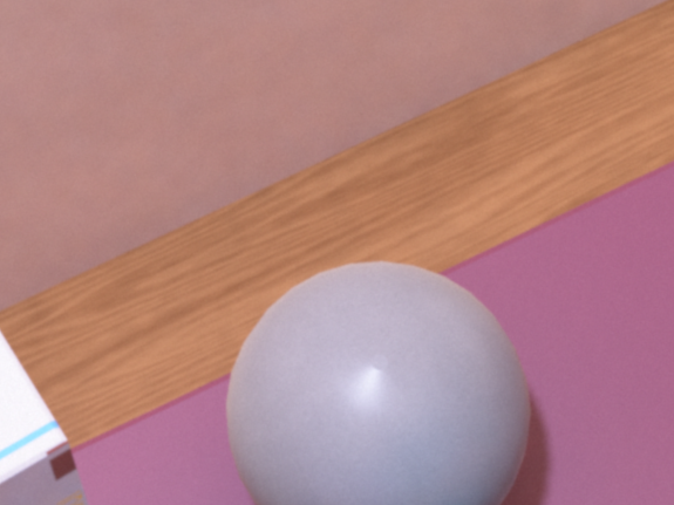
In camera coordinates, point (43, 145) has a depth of 49.4 in.
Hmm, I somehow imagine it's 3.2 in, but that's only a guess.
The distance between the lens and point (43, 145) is 49.4 in.
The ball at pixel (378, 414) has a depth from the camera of 21.8 in.
